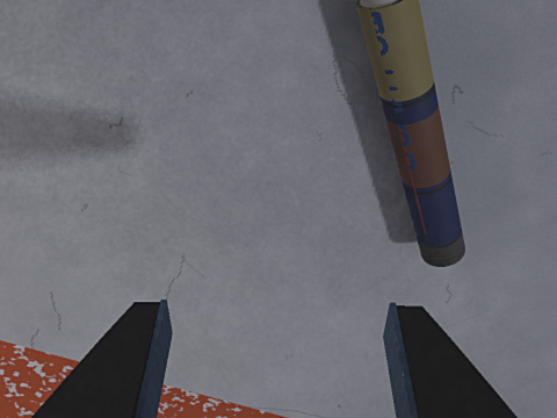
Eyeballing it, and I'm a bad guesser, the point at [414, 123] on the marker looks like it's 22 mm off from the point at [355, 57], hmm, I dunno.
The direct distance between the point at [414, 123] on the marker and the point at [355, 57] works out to 21 mm.
